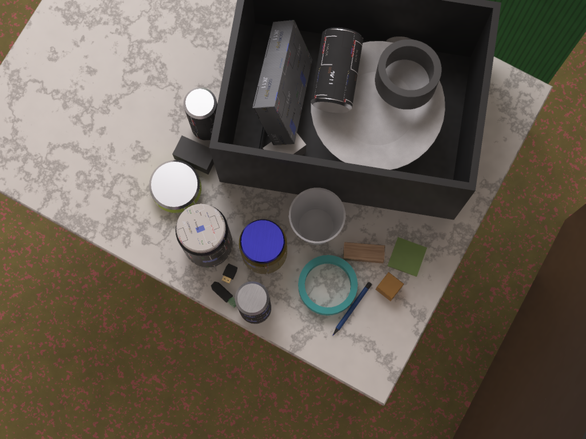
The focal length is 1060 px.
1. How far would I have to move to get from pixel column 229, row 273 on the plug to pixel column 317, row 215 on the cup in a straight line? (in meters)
0.18
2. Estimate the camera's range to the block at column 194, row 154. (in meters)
1.78
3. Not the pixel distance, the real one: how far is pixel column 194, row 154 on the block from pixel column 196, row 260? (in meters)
0.19
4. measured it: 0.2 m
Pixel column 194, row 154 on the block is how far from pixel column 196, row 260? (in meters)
0.2
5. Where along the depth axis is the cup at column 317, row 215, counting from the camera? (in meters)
1.92
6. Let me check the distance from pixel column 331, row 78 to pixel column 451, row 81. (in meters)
0.3
